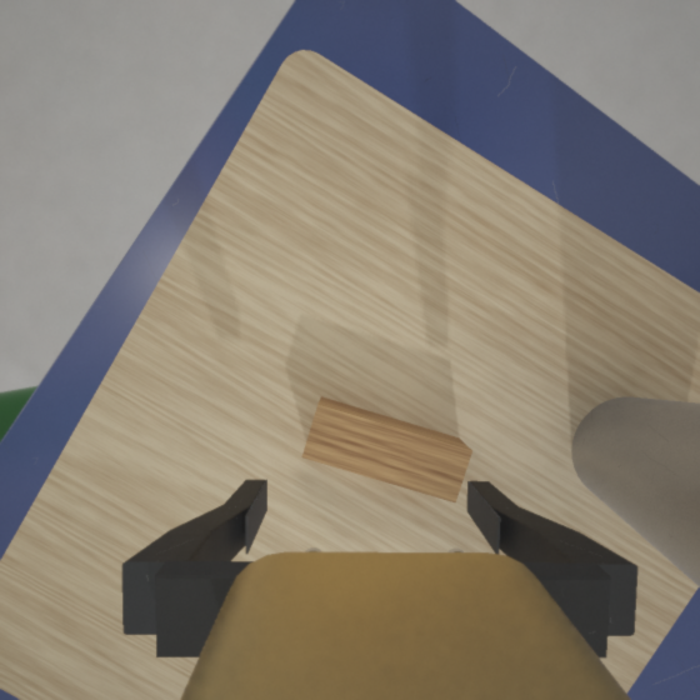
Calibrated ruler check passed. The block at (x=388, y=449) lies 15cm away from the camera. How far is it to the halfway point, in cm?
Going by the figure you gave, it's 7.5 cm.
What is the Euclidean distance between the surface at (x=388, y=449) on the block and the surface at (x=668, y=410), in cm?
Between the surface at (x=388, y=449) on the block and the surface at (x=668, y=410), the distance is 10.8 cm.
